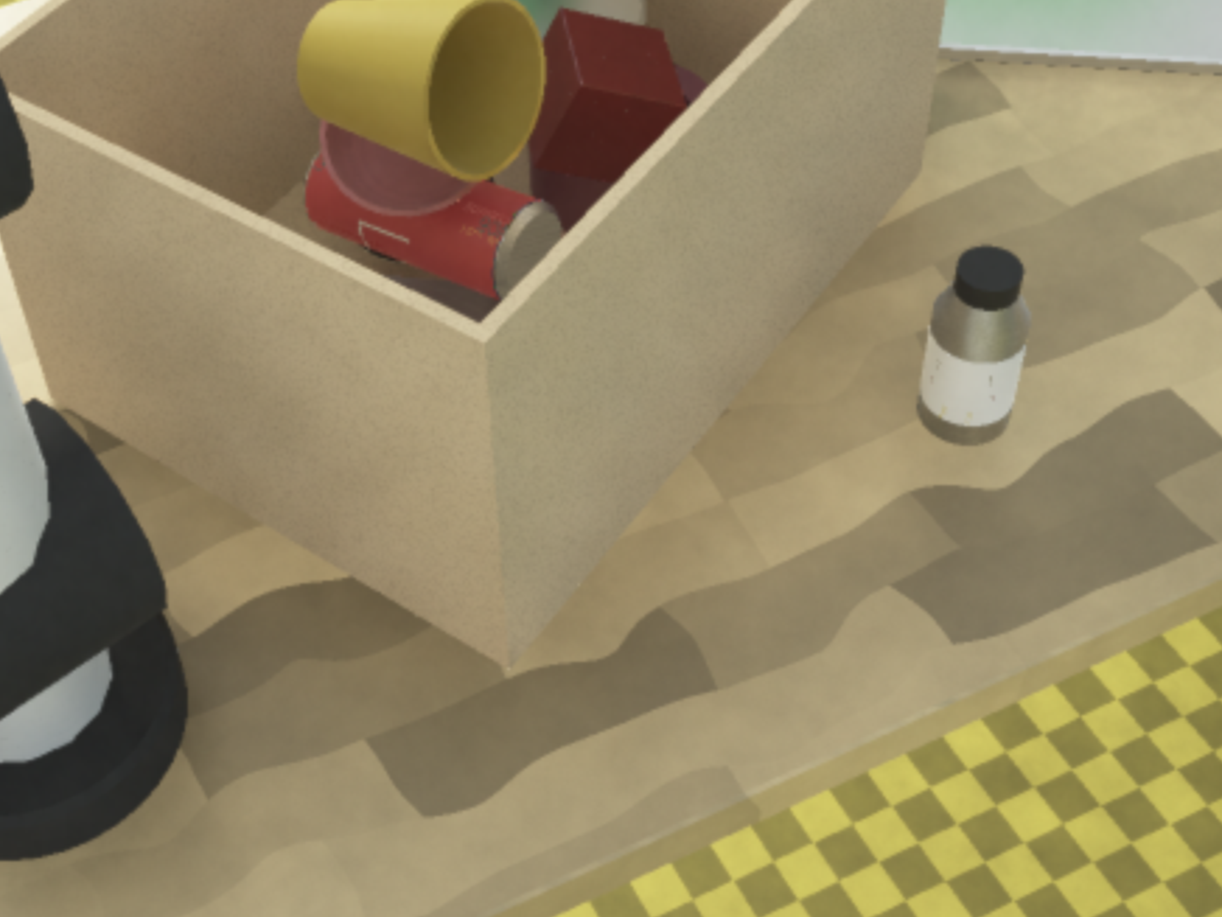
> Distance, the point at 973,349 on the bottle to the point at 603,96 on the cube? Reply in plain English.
0.219 m or so.
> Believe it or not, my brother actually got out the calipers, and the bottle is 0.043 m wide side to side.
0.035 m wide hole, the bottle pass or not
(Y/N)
N
